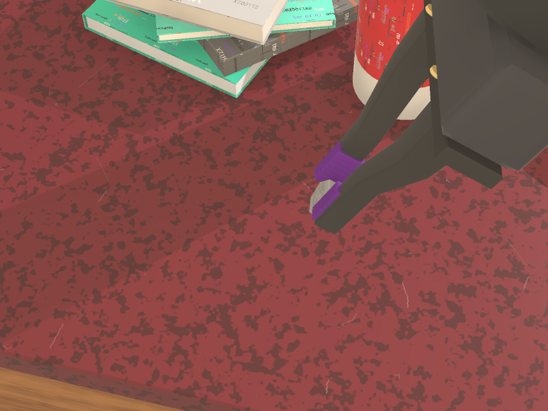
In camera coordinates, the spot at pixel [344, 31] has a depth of 0.916 metres.
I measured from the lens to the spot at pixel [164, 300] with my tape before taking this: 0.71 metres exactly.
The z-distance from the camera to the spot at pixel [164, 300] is 0.71 metres.
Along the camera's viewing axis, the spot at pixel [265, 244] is 0.737 metres out.
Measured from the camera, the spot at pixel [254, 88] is 0.826 metres away.
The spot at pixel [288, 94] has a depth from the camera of 0.821 metres.
